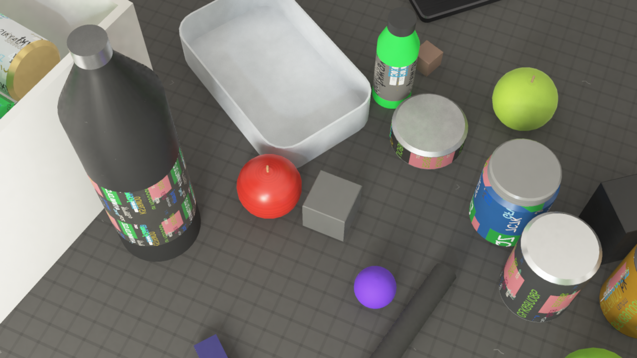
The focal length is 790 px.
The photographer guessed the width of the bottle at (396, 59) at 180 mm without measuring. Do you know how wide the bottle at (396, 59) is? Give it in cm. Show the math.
Depth: about 85.7 cm
Edge pixels: (375, 55), (416, 60)
Size in the image = sqrt((416 - 375)^2 + (60 - 55)^2) = 41 px
Physical size = depth * size in the image / focal length = 85.7 * 41 / 790 = 4.4 cm
